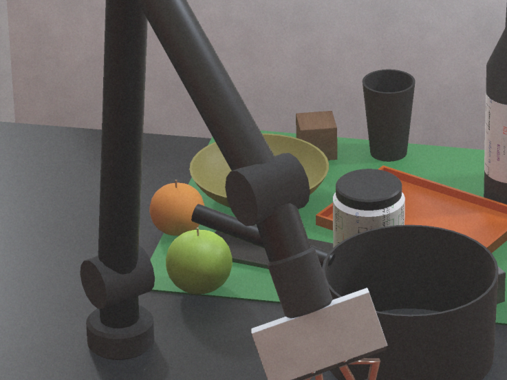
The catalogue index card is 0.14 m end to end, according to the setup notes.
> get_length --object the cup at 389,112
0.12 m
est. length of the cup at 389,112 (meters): 0.12
